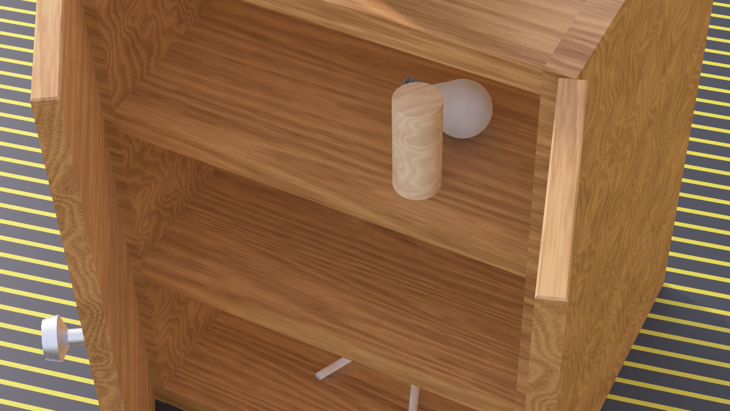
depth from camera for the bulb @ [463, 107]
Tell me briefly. In camera coordinates, the bulb @ [463, 107] has a depth of 92 cm.
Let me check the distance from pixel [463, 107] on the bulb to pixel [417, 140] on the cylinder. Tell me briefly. Between pixel [463, 107] on the bulb and pixel [417, 140] on the cylinder, the distance is 5.5 cm.
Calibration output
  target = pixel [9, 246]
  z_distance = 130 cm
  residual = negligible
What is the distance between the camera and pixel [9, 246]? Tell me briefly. The camera sees pixel [9, 246] at a depth of 130 cm.
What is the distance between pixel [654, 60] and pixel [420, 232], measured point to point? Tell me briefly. Measured in 3D, the distance from pixel [654, 60] to pixel [420, 232] is 17.1 cm.
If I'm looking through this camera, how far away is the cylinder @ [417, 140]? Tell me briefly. The range from the camera to the cylinder @ [417, 140] is 88.7 cm.
